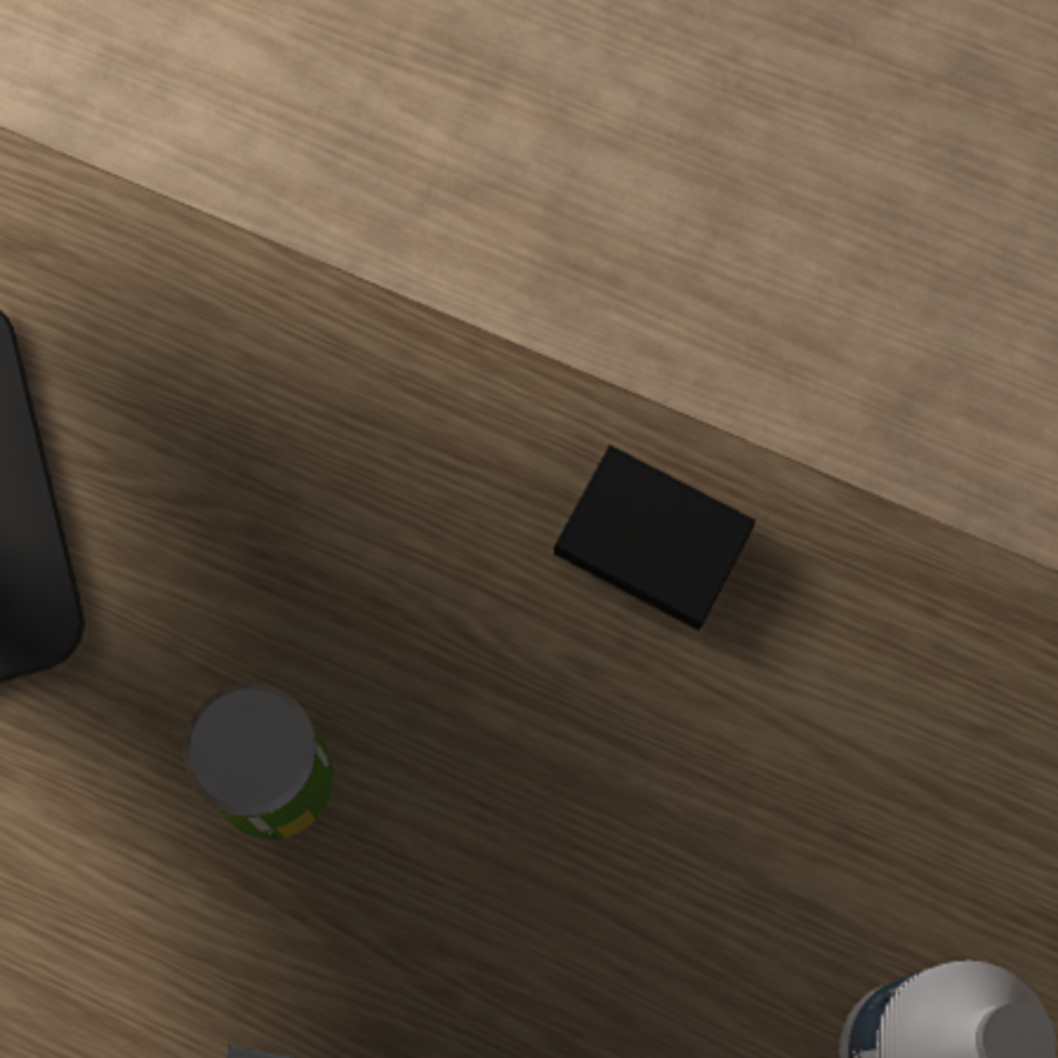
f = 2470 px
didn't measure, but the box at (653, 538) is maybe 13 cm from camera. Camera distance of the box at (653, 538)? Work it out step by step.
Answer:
Real size ≈ 9.0 cm
Endpoints: (581, 499), (727, 575)
Apparent size = √((727 − 581)² + (575 − 499)²) = 165 px
Distance = focal length × real size / apparent size = 2470 × 9.0 / 165 = 134.7 cm
